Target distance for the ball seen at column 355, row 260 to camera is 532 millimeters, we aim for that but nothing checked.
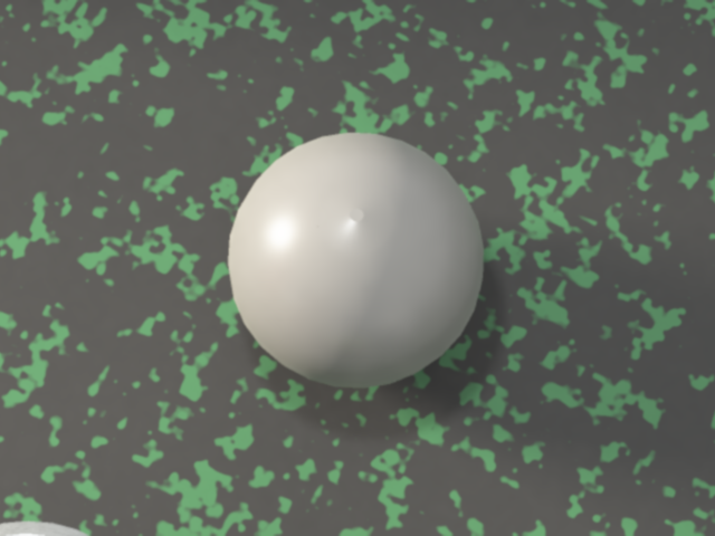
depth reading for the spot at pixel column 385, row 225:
620 millimeters
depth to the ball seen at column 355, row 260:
618 millimeters
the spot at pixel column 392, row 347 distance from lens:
629 millimeters
